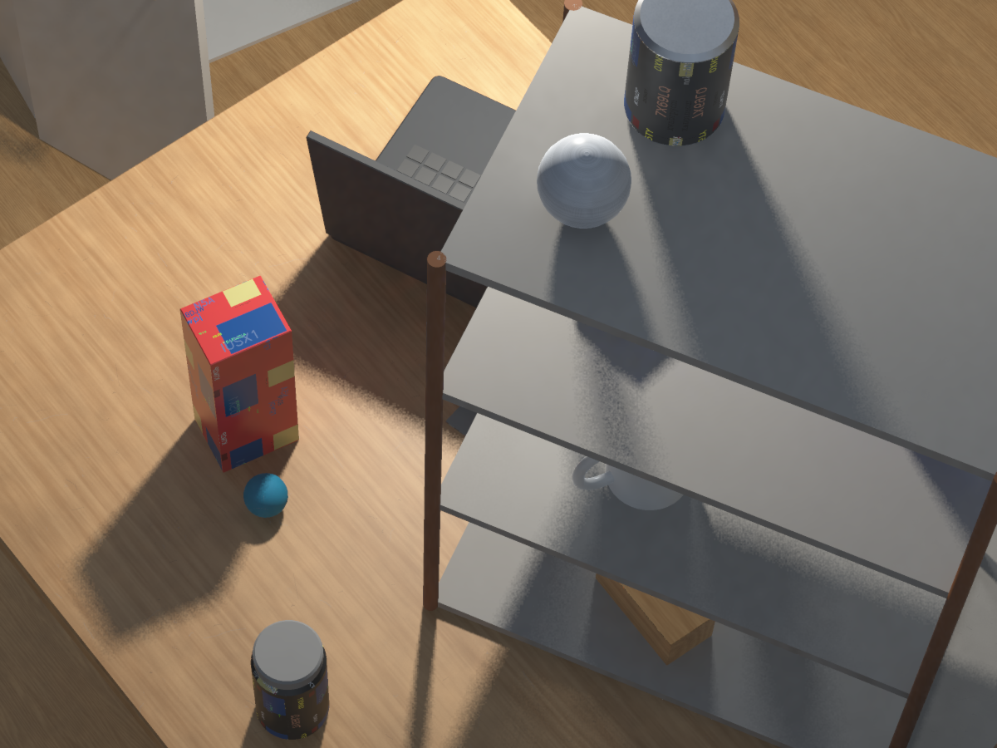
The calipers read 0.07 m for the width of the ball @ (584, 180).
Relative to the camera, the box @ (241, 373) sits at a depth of 2.56 m.
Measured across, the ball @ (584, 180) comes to 0.07 m.
